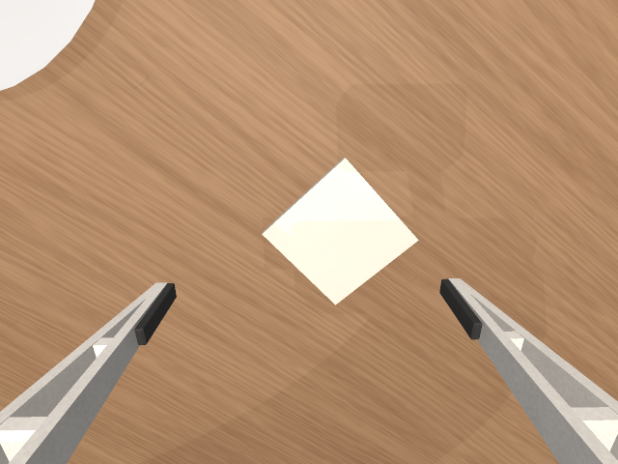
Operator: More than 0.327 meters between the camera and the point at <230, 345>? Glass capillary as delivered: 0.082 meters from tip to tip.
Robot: No.
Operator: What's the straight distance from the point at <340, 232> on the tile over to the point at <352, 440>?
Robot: 0.18 meters
